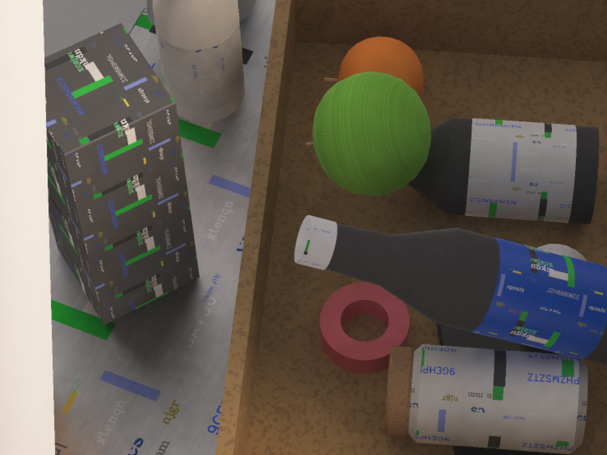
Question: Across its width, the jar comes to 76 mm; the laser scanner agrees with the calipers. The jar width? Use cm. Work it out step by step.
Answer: Actual size ≈ 7.6 cm (your figure)
So the width is 7.6 cm.
